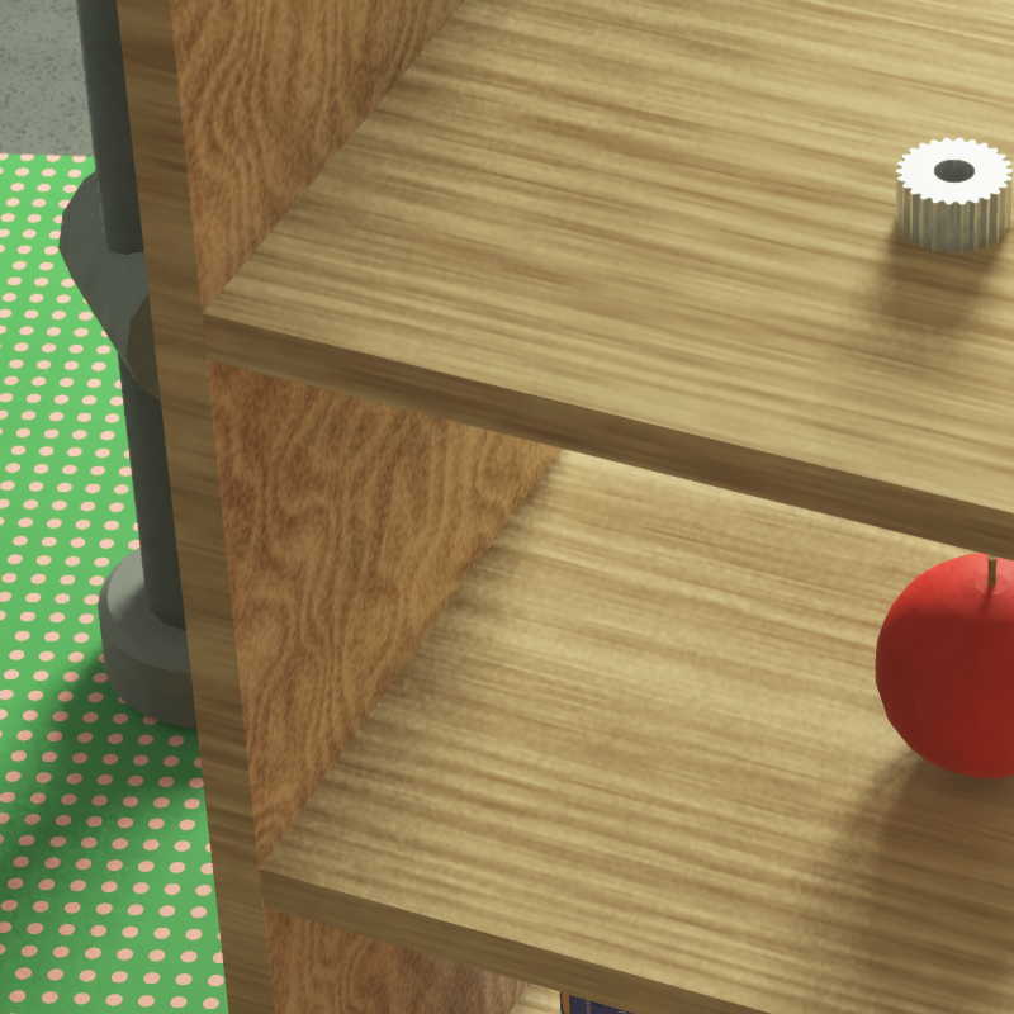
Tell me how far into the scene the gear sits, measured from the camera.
Estimated at 4.3 feet.
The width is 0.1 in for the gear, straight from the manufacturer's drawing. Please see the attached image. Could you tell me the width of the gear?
About 0.1 feet, going by the photo. Is 0.1 in a typo?
